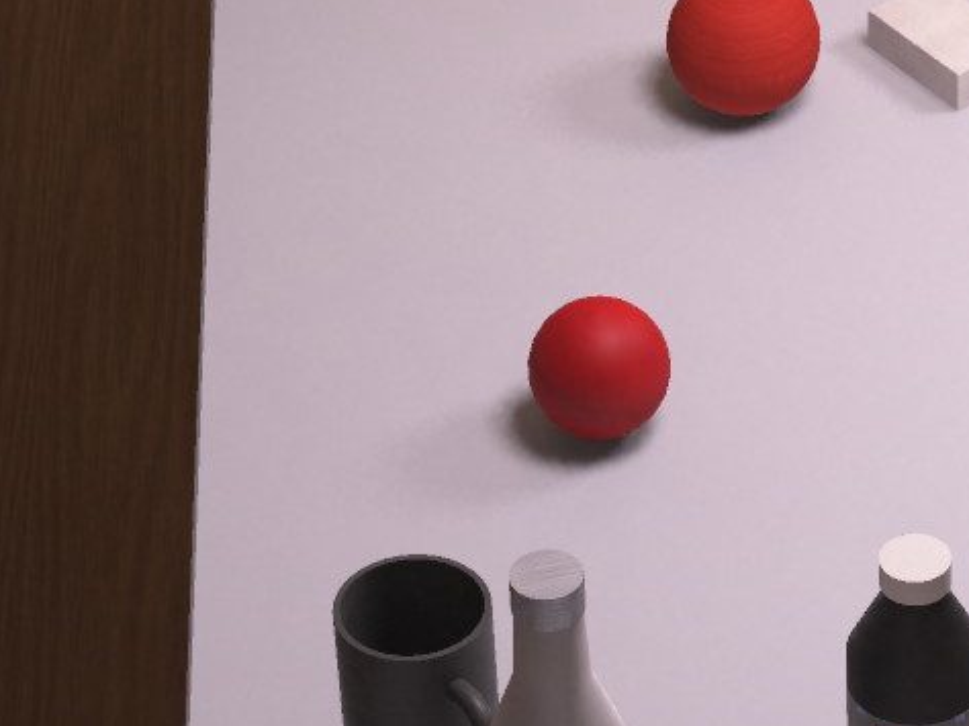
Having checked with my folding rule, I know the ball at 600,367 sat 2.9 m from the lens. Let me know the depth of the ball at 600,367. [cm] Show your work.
Distance from the camera ≈ 290.0 cm (given)
There's nothing to calculate: the depth is 290.0 cm.
